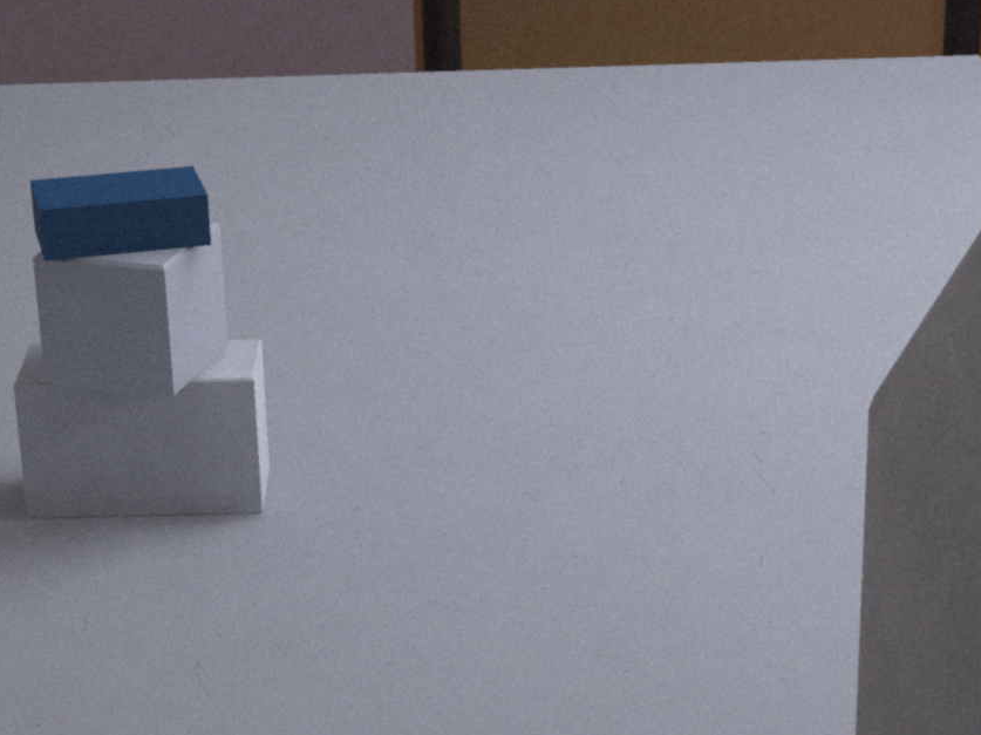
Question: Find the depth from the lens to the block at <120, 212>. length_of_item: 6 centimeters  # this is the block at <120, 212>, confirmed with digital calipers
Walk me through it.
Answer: Physical size ≈ 6.0 cm (your figure)
Opposite edges: (35, 221), (207, 204)
Size in the image = sqrt((207 - 35)^2 + (221 - 204)^2) = 173 px
Focal length ≈ 2660 px
Depth = focal length * physical size / size in the image = 2660 * 6.0 / 173 = 92.3 cm
